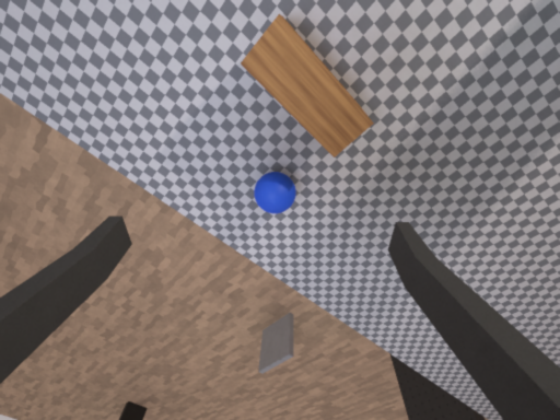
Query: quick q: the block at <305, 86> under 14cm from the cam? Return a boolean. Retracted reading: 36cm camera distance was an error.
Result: false
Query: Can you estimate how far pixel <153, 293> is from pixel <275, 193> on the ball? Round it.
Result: about 183cm
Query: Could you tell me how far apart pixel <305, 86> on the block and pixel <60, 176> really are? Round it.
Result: about 160cm
